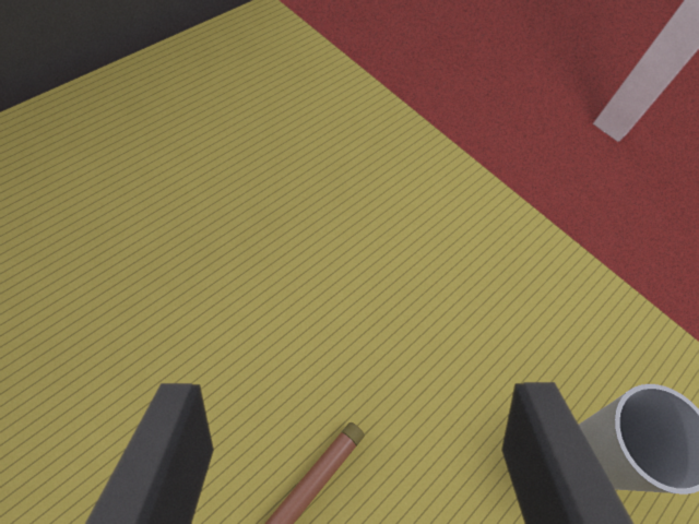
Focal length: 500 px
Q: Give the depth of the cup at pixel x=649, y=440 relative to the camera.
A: 373 mm
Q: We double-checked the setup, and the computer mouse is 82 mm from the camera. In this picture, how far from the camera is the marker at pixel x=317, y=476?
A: 362 mm
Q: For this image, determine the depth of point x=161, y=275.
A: 442 mm
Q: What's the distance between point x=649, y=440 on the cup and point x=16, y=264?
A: 534 mm
